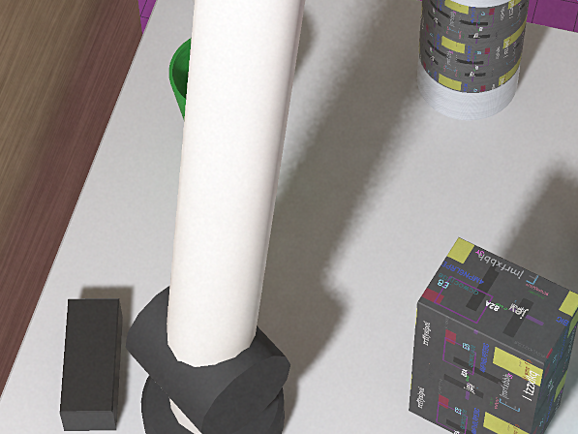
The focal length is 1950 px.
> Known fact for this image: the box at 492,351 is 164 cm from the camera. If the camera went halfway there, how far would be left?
82 cm
